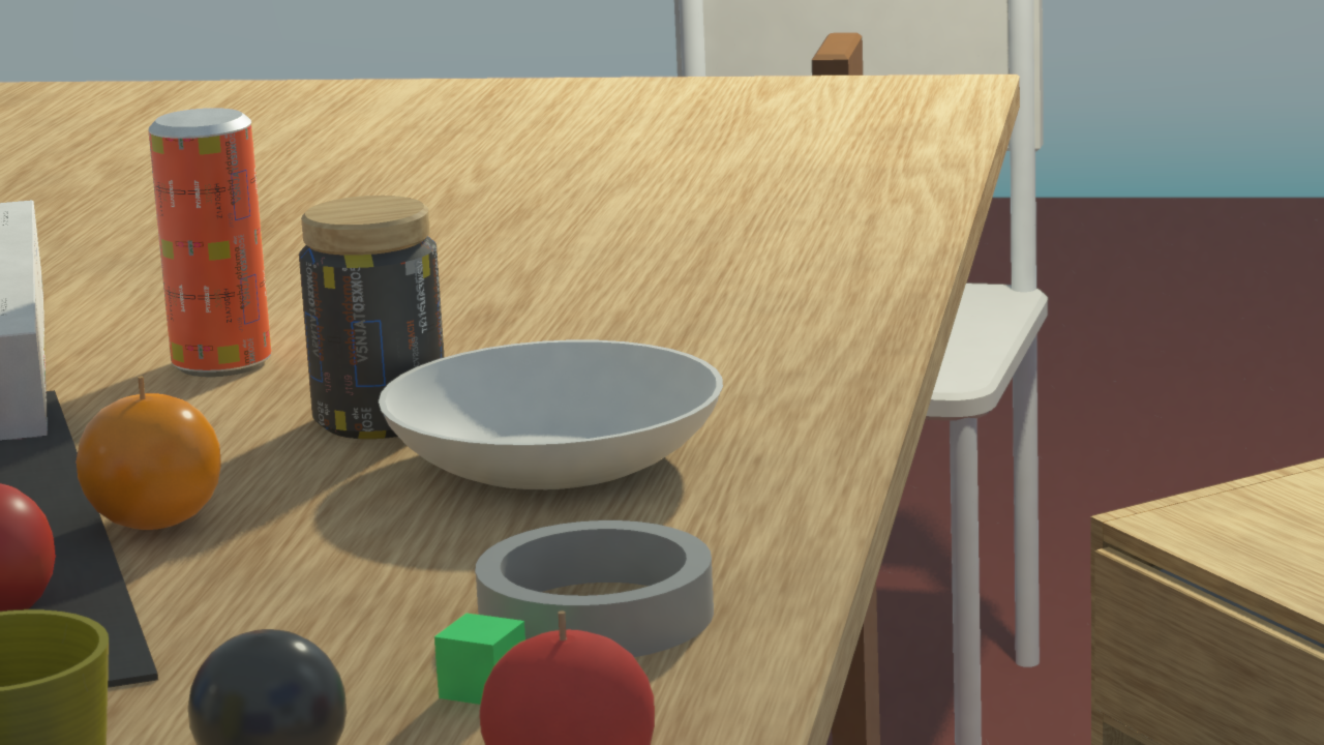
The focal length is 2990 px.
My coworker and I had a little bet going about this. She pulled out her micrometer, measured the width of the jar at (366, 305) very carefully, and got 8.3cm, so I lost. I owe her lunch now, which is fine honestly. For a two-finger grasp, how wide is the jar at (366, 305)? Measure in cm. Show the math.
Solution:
Physical size ≈ 8.3 cm (your figure)
Answer: 8.3 cm
